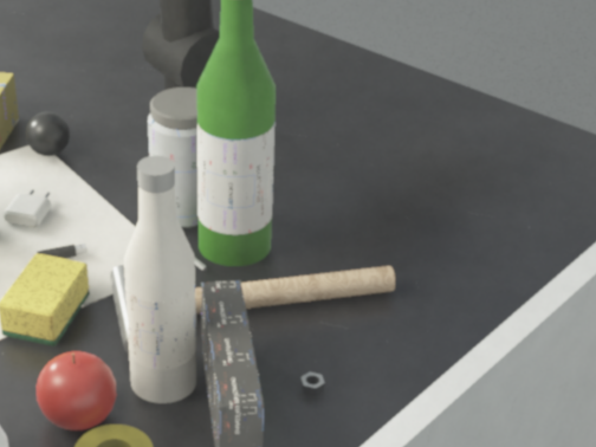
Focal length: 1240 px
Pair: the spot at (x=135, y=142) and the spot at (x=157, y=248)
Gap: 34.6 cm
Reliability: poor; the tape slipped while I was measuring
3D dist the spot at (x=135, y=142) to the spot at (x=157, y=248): 47.9 cm
